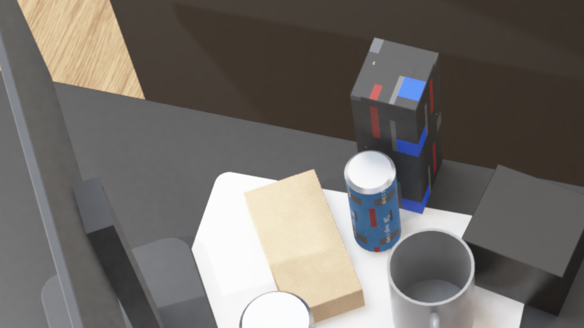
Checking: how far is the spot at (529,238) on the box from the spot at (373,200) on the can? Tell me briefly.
Roughly 0.5ft in a straight line.
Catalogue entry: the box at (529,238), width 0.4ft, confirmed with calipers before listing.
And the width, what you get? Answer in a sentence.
The stated value is 0.4ft.
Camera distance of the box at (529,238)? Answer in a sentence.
That's 4.4ft.
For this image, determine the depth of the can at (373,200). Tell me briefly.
Depth: 4.4ft.
